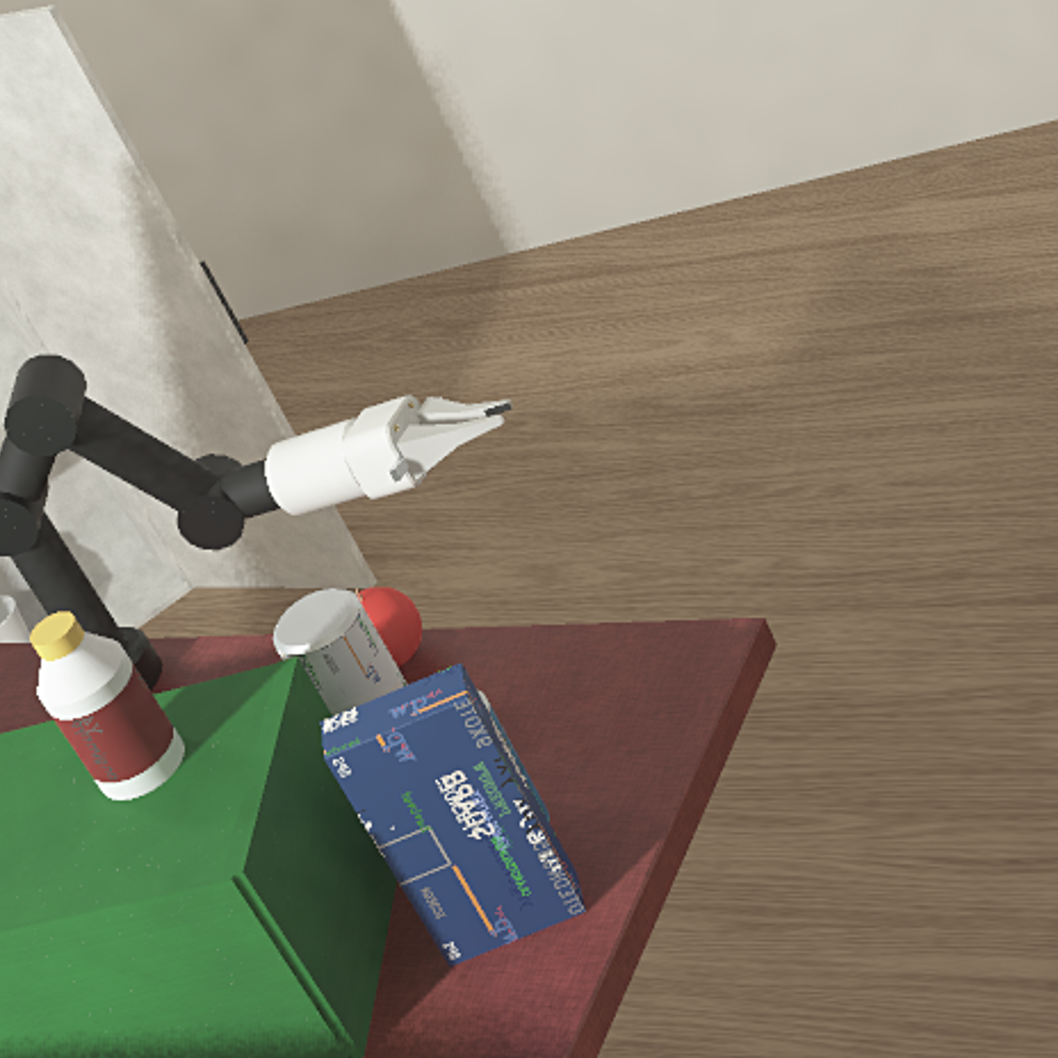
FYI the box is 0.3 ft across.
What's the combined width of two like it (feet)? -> 0.6 ft
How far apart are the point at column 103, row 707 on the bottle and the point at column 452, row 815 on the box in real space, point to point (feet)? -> 0.7 ft
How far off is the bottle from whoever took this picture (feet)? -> 4.7 ft
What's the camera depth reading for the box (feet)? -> 4.7 ft
